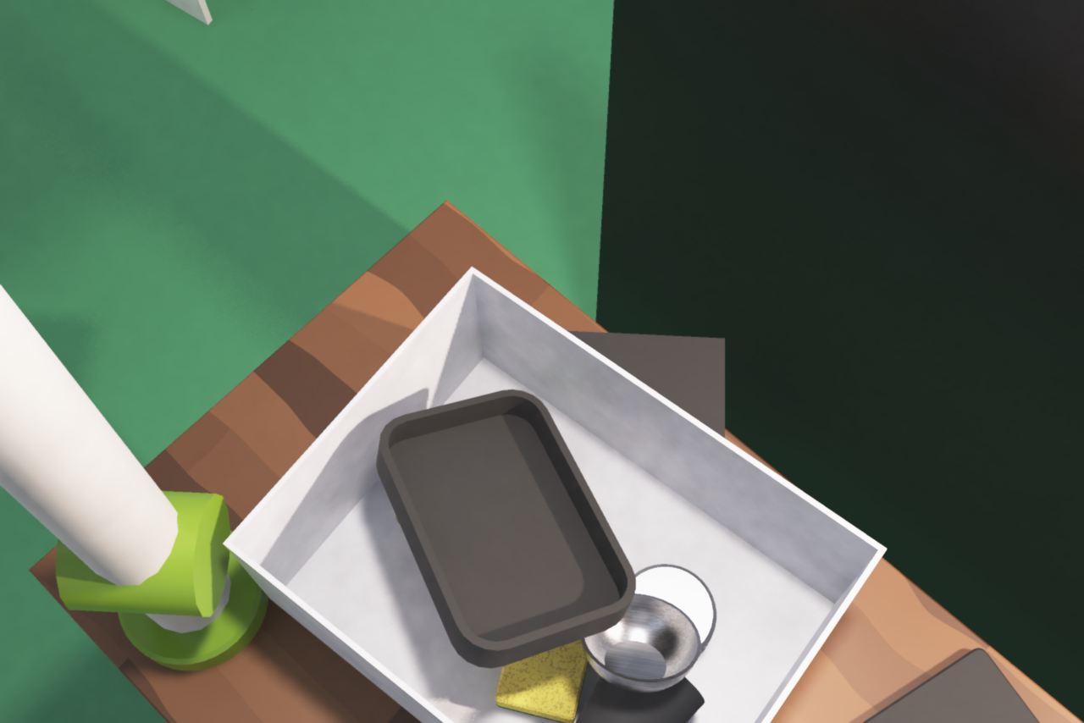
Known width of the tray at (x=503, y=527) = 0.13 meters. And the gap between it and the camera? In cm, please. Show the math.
Real size = 13.0 cm (given)
Edges: (416, 560), (588, 486)
Apparent size = √((588 − 416)² + (560 − 486)²) = 187 px
Focal length ≈ 1250 px
Distance = focal length × real size / apparent size = 1250 × 13.0 / 187 = 86.9 cm
